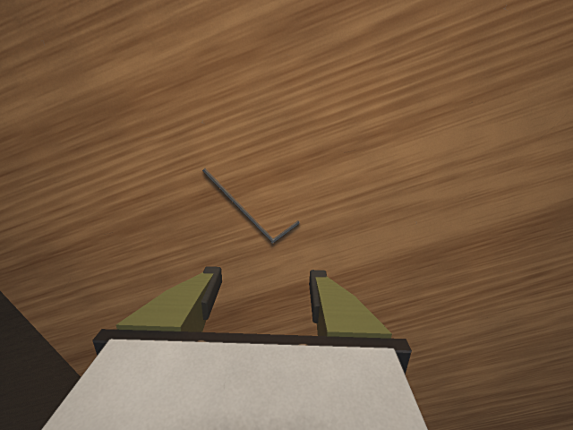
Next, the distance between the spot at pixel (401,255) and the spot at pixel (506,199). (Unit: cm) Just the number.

9

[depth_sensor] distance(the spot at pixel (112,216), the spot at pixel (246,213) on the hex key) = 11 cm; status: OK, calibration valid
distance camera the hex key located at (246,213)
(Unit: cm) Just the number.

22.6

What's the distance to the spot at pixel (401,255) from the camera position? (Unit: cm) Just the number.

24.6

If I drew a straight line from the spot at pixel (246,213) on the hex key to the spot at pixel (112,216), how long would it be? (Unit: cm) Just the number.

11

